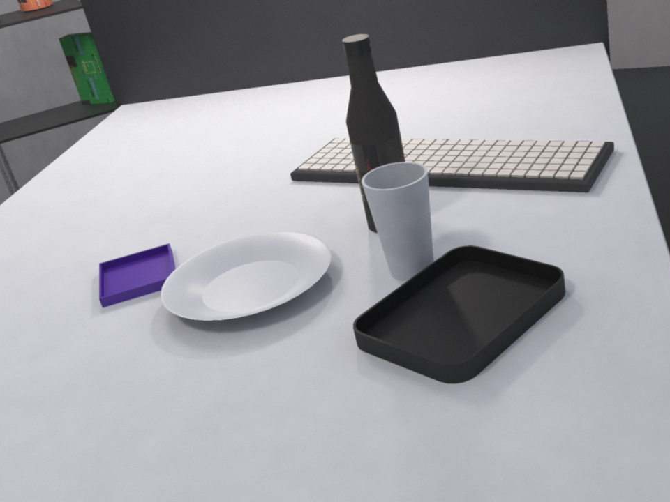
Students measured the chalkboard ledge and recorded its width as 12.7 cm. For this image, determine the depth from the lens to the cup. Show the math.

Actual size ≈ 11.9 cm
Opposite edges: (390, 164), (423, 269)
Apparent size = √((423 − 390)² + (269 − 164)²) = 110 px
Focal length ≈ 850 px
Distance from the camera = focal length × actual size ÷ apparent size = 850 × 11.9 ÷ 110 = 92.0 cm
